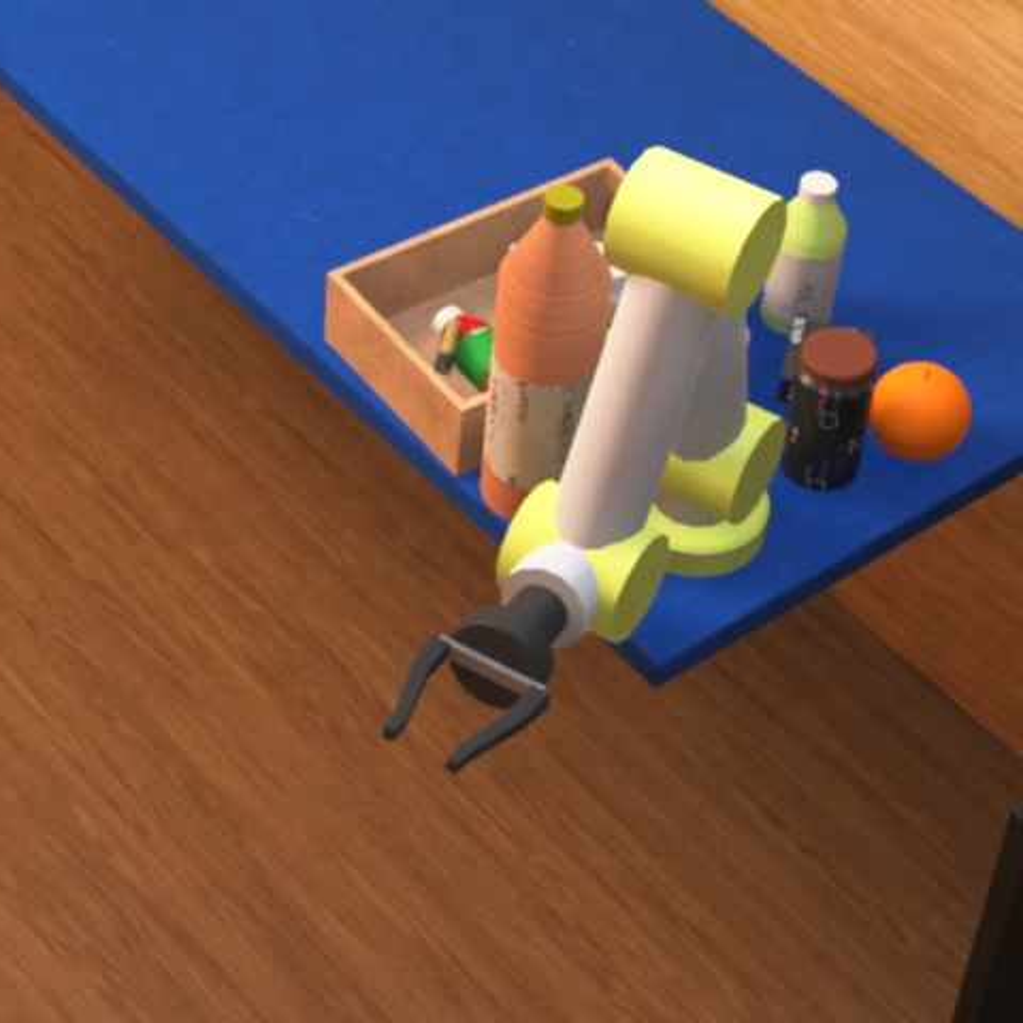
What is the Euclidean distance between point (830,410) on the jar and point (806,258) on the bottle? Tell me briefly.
0.2 meters or so.

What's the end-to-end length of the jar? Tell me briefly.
Estimated 0.14 meters.

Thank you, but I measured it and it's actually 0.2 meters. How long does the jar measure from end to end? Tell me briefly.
0.2 meters.

